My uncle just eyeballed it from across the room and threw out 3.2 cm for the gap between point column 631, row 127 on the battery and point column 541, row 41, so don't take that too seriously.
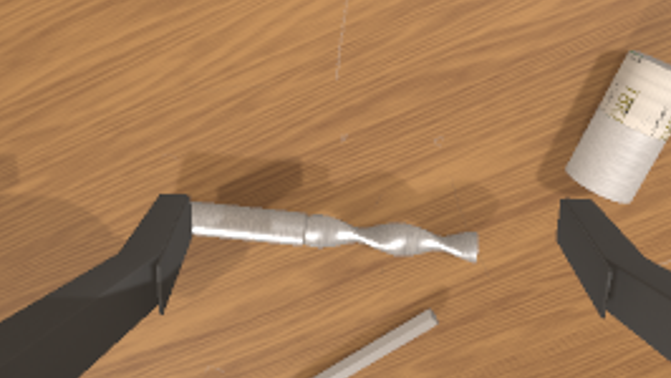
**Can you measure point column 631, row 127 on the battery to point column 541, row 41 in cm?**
I'd say 4.4 cm.

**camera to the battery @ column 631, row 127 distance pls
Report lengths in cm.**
Roughly 25.4 cm from the viewpoint.

